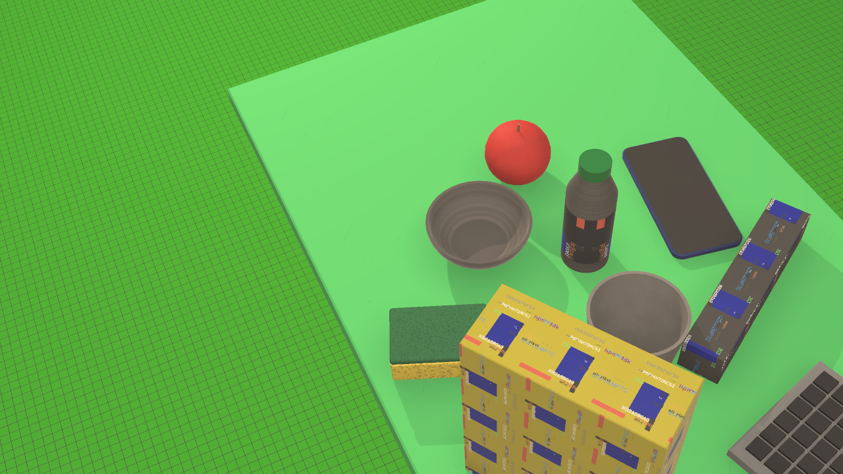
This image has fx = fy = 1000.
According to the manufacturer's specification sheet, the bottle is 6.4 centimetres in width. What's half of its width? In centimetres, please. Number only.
3.2

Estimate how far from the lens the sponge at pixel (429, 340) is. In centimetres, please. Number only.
126.5

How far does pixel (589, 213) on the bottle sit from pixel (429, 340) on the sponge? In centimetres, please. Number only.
26.1

